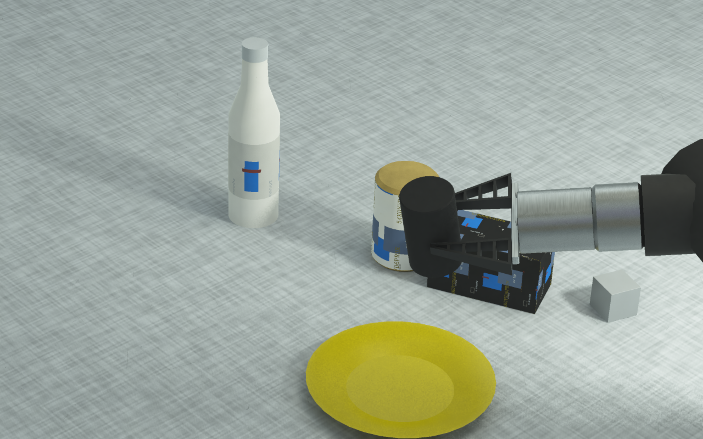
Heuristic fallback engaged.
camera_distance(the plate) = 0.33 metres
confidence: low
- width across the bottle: 0.06 metres.
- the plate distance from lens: 1.97 metres.
